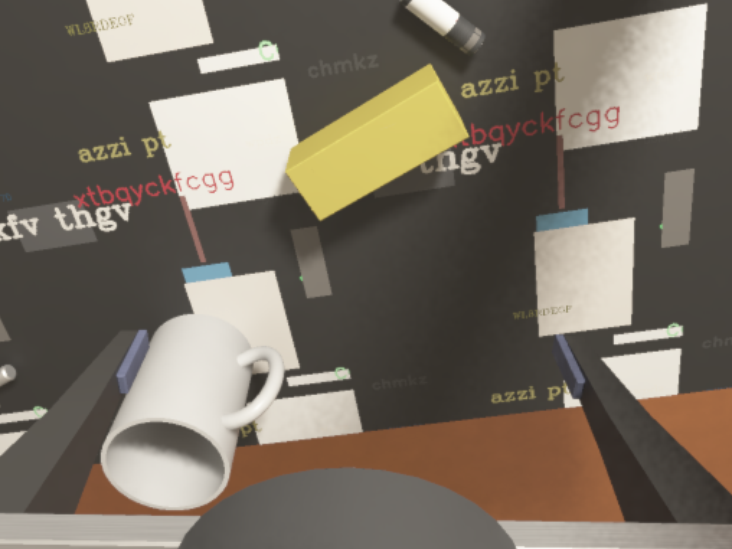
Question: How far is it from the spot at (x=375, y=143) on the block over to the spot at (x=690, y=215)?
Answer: Approximately 219mm

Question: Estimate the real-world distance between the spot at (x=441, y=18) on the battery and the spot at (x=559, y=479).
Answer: Approximately 1588mm

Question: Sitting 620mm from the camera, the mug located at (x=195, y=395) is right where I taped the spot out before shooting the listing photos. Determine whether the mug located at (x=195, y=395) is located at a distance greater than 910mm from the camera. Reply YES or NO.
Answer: NO

